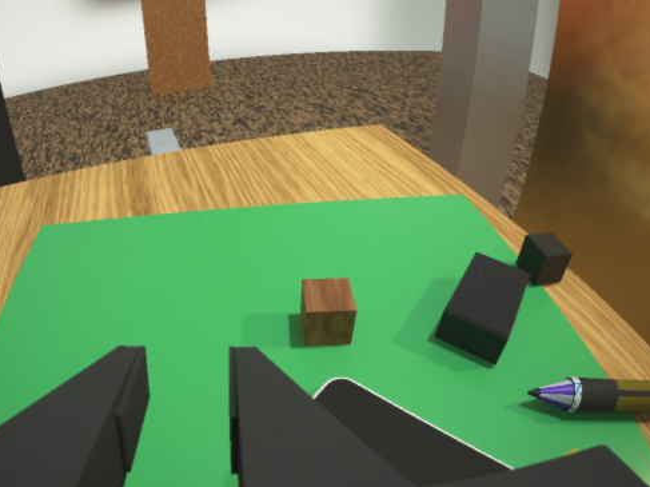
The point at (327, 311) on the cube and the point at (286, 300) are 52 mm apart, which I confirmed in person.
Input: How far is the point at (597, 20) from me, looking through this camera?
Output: 551 mm
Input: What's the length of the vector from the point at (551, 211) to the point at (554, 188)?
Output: 41 mm
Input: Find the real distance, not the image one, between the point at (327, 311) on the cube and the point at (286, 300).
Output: 52 mm
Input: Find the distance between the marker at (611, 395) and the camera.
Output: 214 mm
